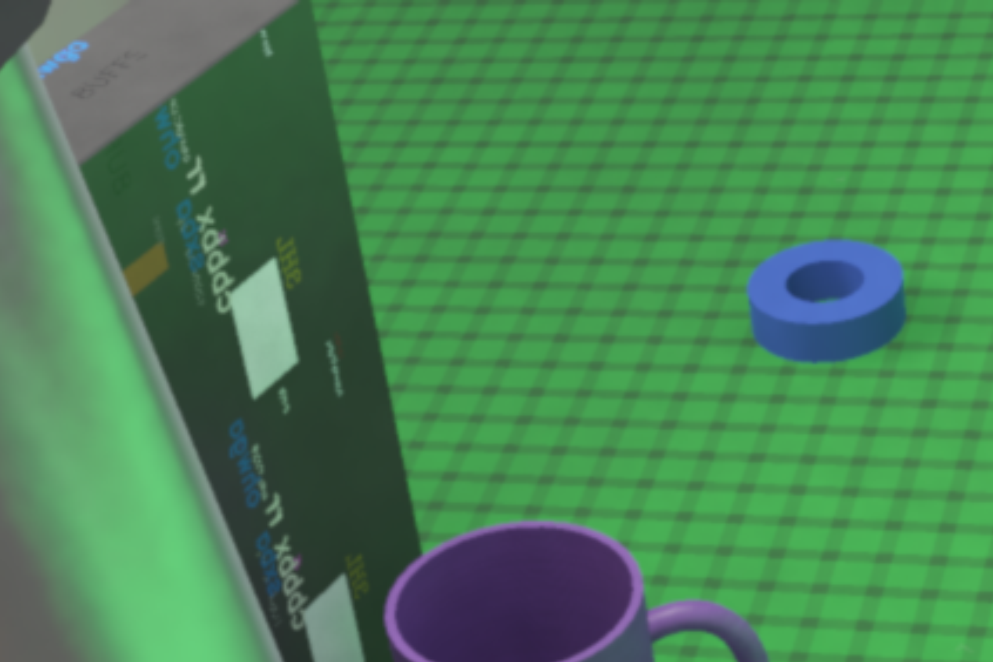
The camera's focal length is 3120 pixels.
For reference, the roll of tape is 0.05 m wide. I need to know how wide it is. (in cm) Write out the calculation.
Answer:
Physical span ≈ 5.0 cm (given)
No estimate is needed, so the answer is 5.0 cm.
